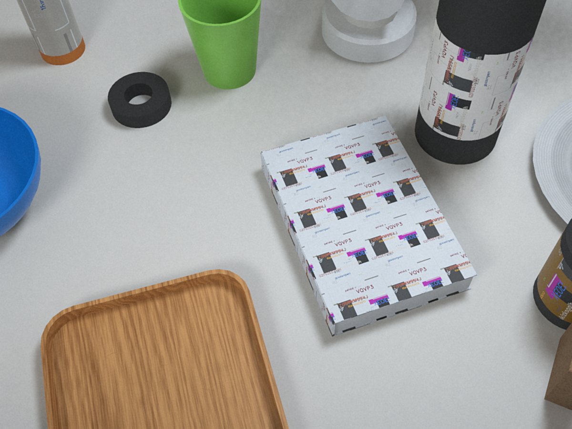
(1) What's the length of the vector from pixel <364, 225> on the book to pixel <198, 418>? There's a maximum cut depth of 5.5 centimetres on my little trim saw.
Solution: 23.1 centimetres
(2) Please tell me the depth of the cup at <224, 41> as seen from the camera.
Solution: 71.4 centimetres
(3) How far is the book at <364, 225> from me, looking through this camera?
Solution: 64.7 centimetres
